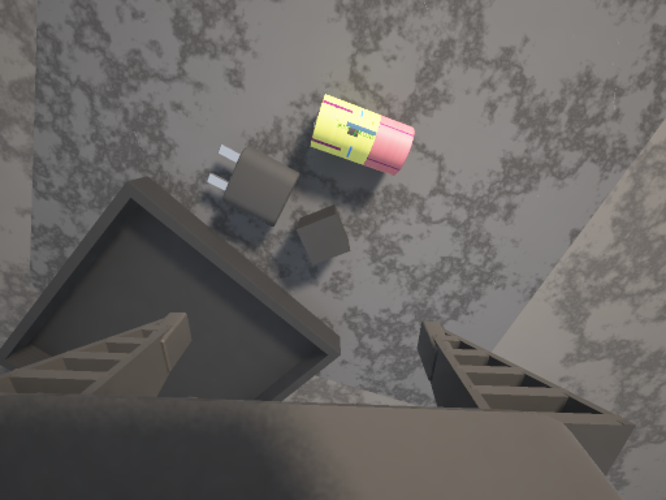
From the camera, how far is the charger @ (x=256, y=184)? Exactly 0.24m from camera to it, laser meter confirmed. 0.24m
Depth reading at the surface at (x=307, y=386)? 0.362m
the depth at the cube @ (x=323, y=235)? 0.251m
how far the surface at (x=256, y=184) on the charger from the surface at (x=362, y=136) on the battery 0.092m
